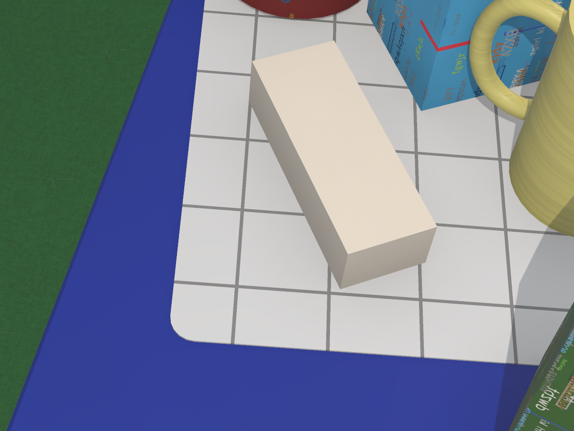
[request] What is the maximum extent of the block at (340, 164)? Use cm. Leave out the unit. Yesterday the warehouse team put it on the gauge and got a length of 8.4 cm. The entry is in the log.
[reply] 8.4
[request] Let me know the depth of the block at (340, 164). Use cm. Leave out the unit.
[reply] 36.8
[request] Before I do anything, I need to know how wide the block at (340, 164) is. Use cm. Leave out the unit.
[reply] 3.6
